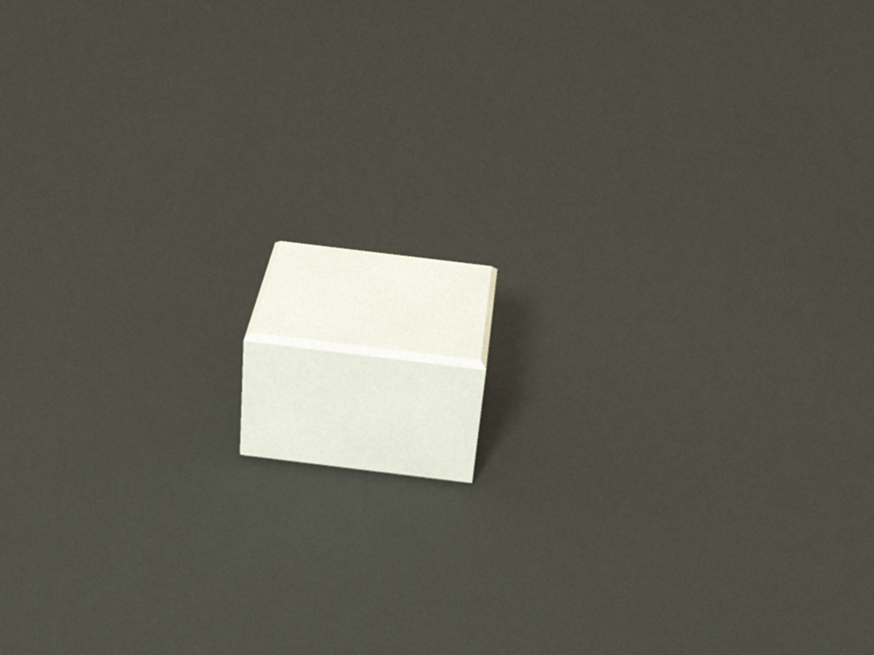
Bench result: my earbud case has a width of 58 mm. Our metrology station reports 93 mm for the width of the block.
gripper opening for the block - 93 mm.
